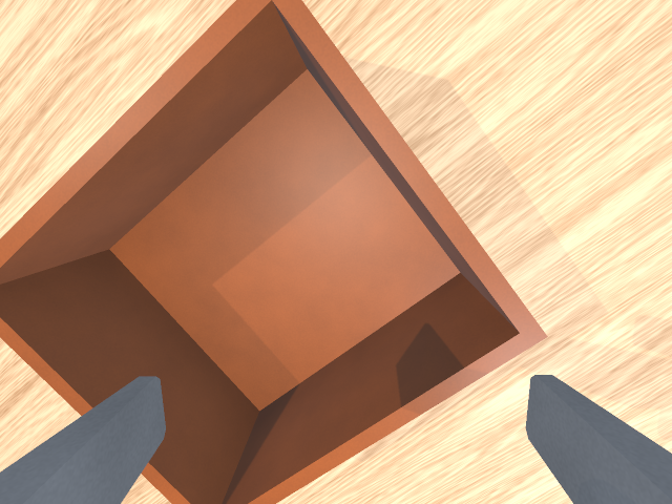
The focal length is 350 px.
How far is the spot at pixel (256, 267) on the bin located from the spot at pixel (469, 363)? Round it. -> Approximately 12 centimetres
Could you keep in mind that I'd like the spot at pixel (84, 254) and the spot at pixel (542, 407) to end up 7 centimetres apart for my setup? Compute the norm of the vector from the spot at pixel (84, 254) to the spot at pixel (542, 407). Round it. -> Approximately 21 centimetres
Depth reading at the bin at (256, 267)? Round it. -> Approximately 20 centimetres
